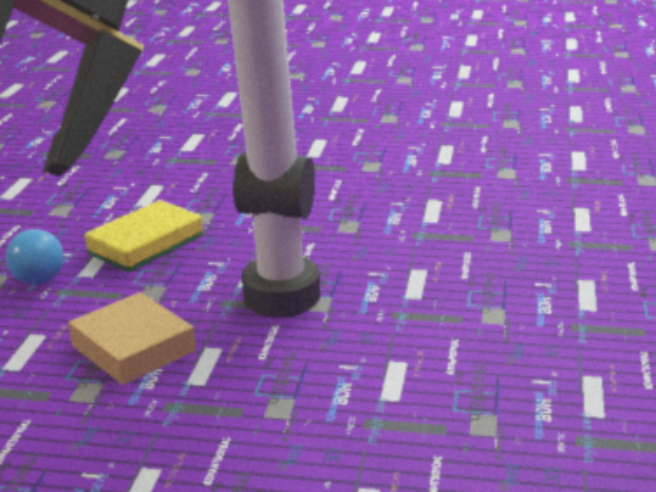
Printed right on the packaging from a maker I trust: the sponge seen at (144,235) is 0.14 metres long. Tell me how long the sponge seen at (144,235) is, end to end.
0.14 metres
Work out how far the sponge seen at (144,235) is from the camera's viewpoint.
1.303 metres
